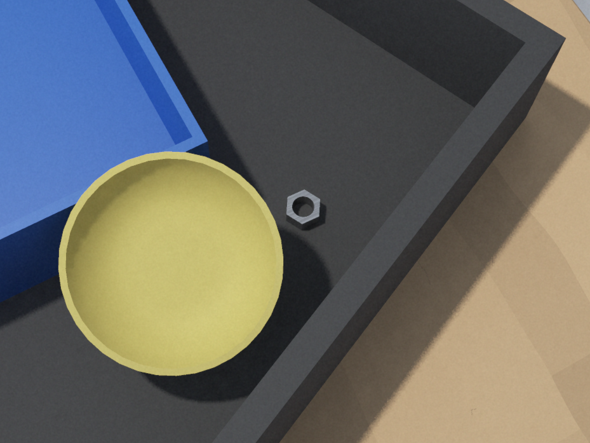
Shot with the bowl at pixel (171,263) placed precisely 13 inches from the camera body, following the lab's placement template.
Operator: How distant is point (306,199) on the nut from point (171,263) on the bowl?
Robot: approximately 2.5 inches
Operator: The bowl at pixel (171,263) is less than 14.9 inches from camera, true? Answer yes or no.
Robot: yes
